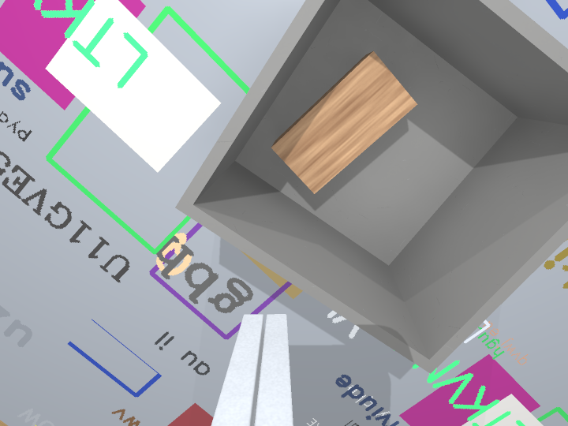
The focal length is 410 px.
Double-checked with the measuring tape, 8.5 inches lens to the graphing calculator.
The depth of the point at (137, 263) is 10.1 inches.
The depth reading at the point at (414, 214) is 9.1 inches.
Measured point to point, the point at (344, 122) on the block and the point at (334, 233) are 2.6 inches apart.
